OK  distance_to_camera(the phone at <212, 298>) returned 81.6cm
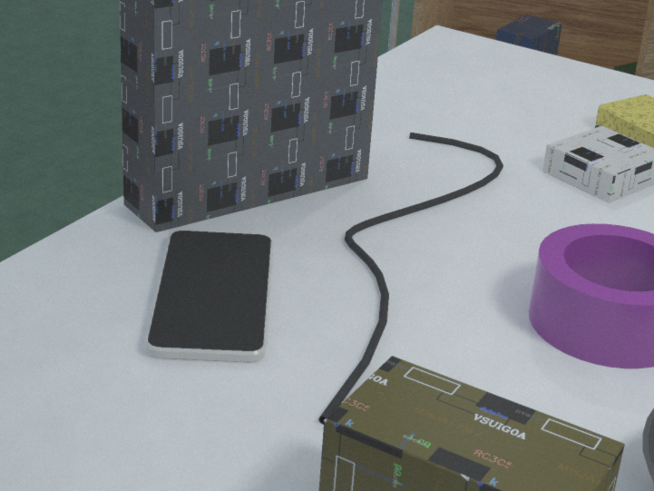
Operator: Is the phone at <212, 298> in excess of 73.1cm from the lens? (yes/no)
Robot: yes
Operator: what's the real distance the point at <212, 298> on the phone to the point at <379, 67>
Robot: The straight-line distance between the point at <212, 298> on the phone and the point at <379, 67> is 49cm.
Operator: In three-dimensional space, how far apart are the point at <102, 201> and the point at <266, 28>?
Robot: A string stretched from the point at <102, 201> to the point at <266, 28> would measure 211.8cm.
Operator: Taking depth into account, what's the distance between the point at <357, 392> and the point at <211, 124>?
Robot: Going straight from the point at <357, 392> to the point at <211, 124> covers 33.2cm.
